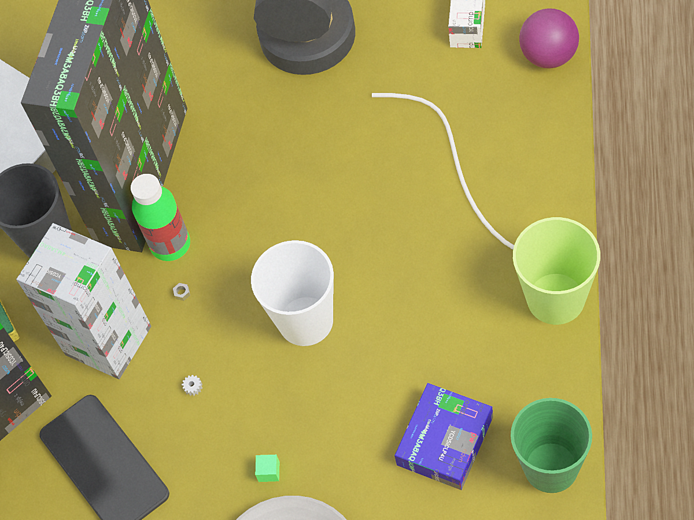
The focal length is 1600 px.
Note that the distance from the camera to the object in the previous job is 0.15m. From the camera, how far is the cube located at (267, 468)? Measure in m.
Around 1.6m.
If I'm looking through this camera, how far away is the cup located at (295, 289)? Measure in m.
Around 1.7m.
